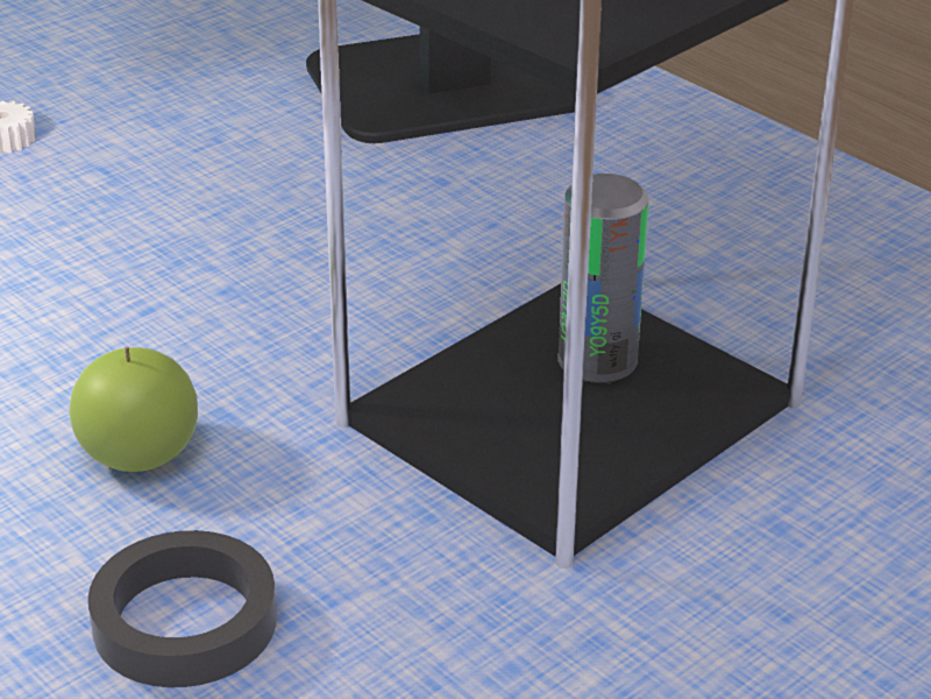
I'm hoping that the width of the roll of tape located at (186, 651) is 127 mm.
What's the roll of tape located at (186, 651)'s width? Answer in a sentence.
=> Width-wise, the roll of tape located at (186, 651) comes in at 102 mm.
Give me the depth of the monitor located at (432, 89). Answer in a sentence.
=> The z-distance from the camera to the monitor located at (432, 89) is 1592 mm.
